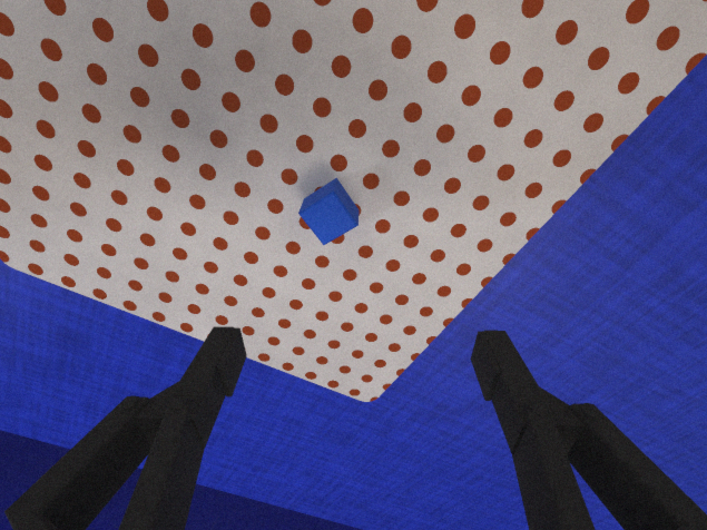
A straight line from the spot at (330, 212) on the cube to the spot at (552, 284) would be 16.9 centimeters long.
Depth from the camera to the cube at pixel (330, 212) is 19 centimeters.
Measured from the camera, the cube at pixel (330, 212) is 19 centimeters away.
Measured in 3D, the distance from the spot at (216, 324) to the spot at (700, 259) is 34.4 centimeters.
